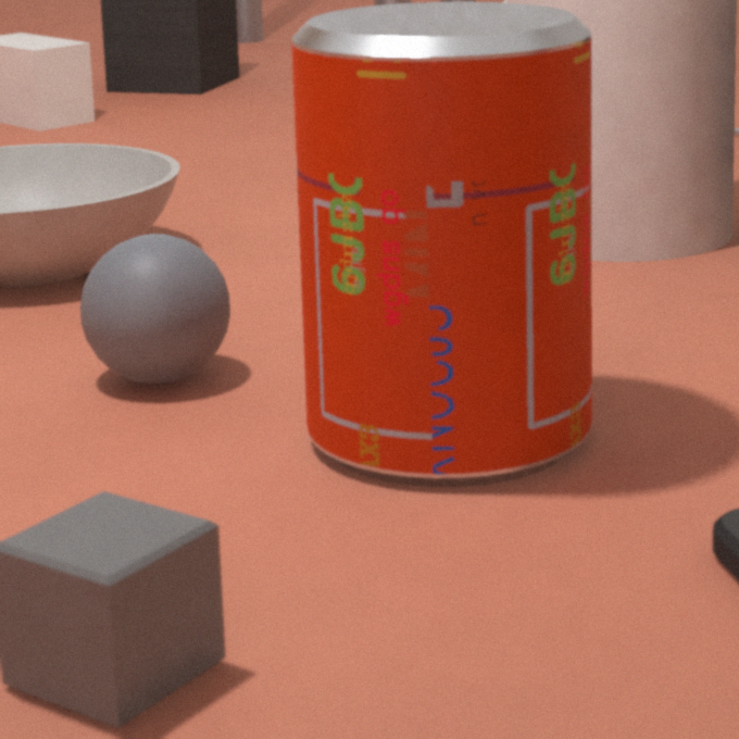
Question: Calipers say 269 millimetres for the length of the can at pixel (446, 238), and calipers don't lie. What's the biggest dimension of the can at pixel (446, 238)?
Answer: 269 millimetres

